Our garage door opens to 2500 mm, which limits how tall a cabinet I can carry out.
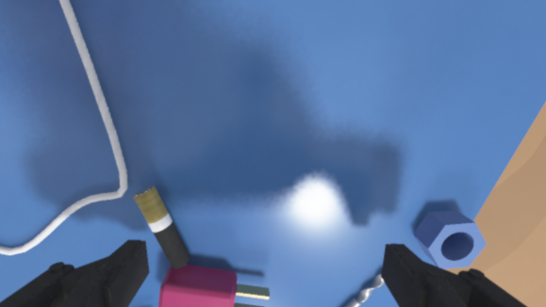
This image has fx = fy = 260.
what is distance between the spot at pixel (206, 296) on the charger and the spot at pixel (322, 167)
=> Approx. 86 mm
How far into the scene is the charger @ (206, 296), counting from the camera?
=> Approx. 127 mm
